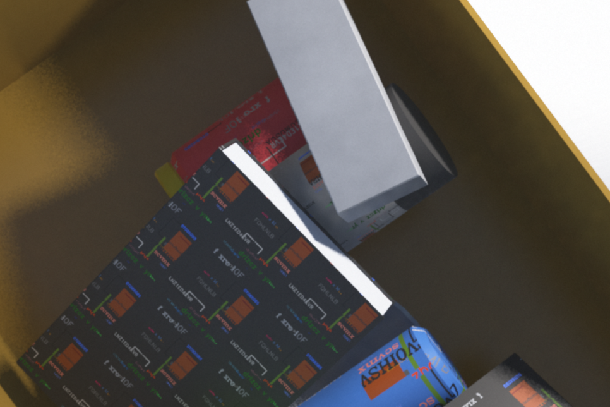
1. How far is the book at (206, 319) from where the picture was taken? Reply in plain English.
Estimated at 35.5 inches.
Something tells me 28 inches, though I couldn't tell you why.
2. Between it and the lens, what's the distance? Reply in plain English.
The book at (206, 319) sits about 35.5 inches away.
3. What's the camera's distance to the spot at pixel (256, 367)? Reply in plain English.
I'd say 35.4 inches.
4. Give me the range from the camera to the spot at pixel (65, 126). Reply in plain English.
42.7 inches.
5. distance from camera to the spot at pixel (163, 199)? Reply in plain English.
The camera is 42.5 inches from the spot at pixel (163, 199).
